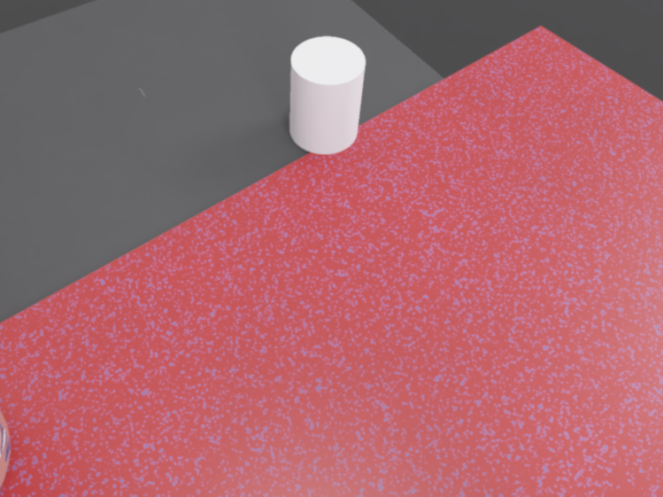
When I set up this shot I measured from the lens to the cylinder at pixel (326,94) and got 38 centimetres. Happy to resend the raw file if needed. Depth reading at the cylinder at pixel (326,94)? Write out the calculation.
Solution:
Distance ≈ 38.0 cm (your figure)
No estimate is needed, so the answer is 38.0 cm.
